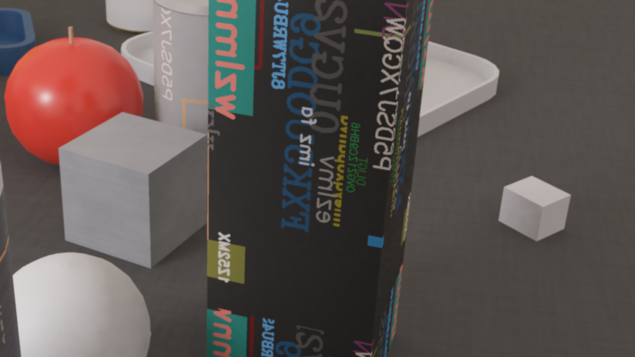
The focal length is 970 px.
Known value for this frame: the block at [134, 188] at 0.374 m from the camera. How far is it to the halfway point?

0.187 m

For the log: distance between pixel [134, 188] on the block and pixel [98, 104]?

0.073 m

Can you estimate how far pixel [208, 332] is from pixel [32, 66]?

0.178 m

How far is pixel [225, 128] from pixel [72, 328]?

0.074 m

